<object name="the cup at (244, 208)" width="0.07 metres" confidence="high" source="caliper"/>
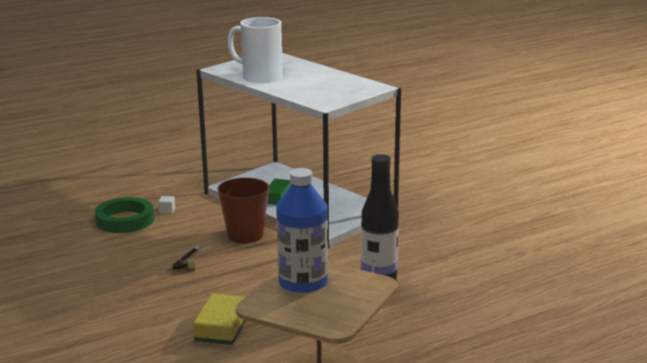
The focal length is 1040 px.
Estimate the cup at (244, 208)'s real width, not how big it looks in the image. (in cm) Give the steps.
Real size = 7.0 cm (given)
No estimate is needed, so the answer is 7.0 cm.
